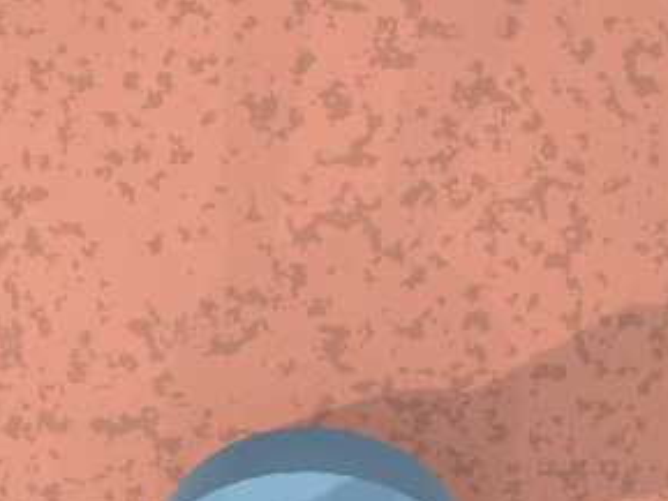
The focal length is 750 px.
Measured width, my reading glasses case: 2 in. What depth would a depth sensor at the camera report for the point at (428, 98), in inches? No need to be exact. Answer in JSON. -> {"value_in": 5}
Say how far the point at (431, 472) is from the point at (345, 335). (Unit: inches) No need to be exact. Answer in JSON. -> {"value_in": 1}
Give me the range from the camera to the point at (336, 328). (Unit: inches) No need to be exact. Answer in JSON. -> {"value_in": 5}
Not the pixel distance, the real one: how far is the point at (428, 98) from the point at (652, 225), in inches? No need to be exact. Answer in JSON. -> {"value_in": 2}
